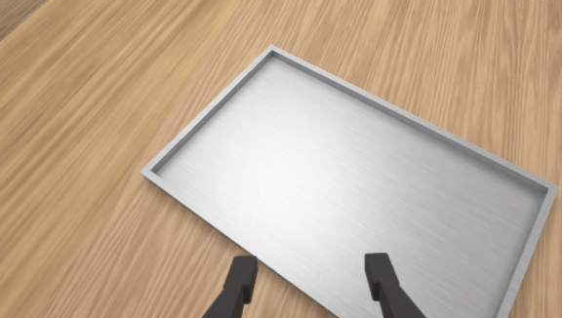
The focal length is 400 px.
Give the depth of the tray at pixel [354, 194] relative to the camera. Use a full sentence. The distance from the camera to the tray at pixel [354, 194] is 269 millimeters.
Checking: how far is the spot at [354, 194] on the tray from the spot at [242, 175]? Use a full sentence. The Euclidean distance from the spot at [354, 194] on the tray to the spot at [242, 175] measures 79 millimeters.
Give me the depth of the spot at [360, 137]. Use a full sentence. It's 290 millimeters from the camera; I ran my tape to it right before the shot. The camera sees the spot at [360, 137] at a depth of 290 millimeters.
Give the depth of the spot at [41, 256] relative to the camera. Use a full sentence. In camera coordinates, the spot at [41, 256] has a depth of 273 millimeters.
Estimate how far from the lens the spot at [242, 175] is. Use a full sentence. The distance from the camera to the spot at [242, 175] is 284 millimeters.
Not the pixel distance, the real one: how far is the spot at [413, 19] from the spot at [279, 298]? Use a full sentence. A string stretched from the spot at [413, 19] to the spot at [279, 298] would measure 267 millimeters.
